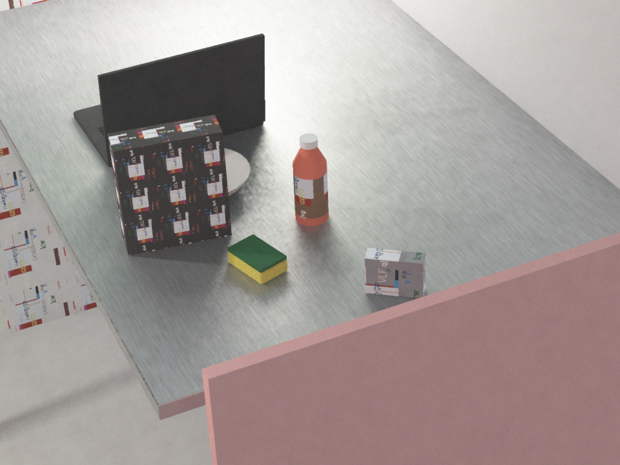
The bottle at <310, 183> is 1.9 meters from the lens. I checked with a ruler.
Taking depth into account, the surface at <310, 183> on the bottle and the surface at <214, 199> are 0.14 meters apart.
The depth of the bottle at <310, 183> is 1.9 meters.
